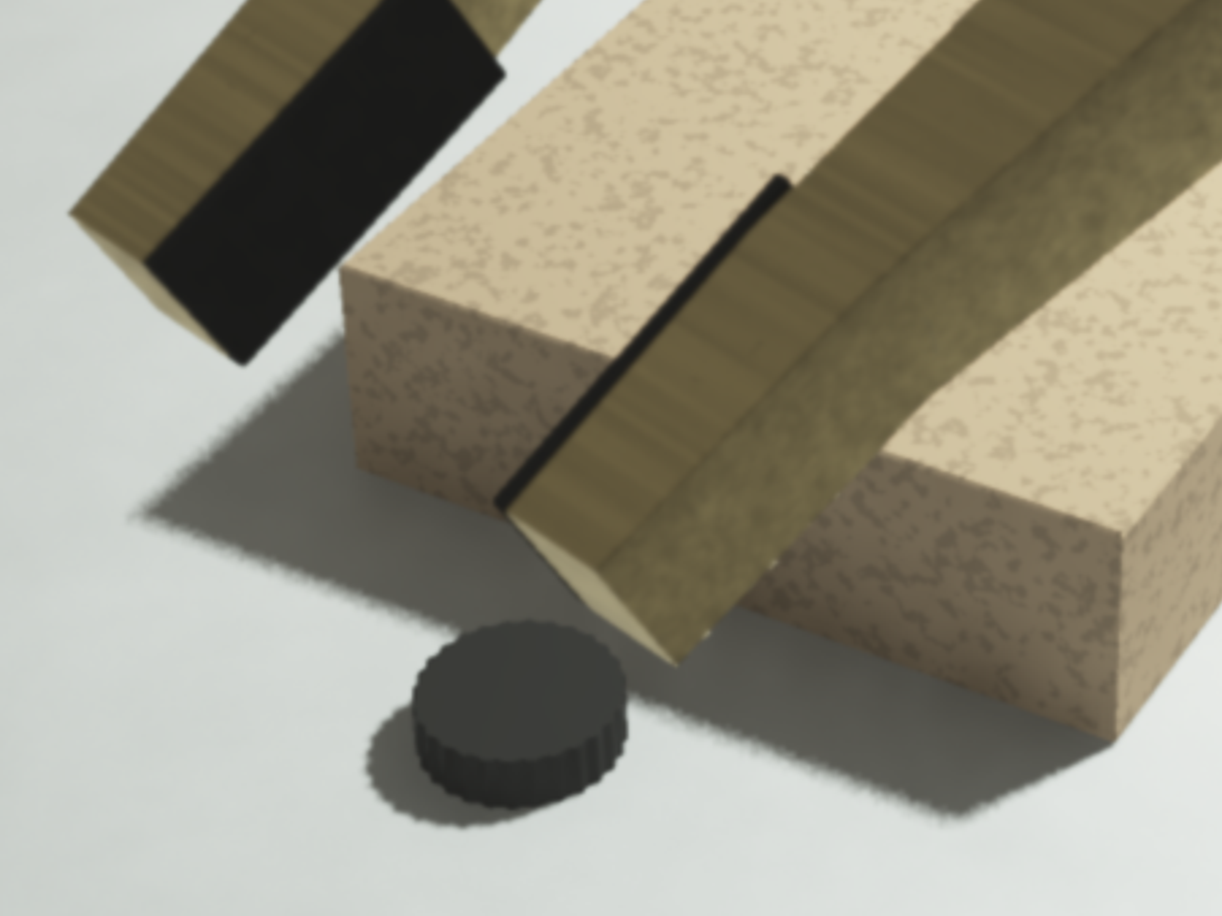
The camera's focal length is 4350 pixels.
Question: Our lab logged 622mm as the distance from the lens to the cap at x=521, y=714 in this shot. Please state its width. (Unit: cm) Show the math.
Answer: Depth = 62.2 cm (from the question)
Edge pixels: (413, 715), (627, 715)
Size in pixels = 627 - 413 = 214 px
Real size = depth * size in pixels / focal length = 62.2 * 214 / 4350 = 3.1 cm
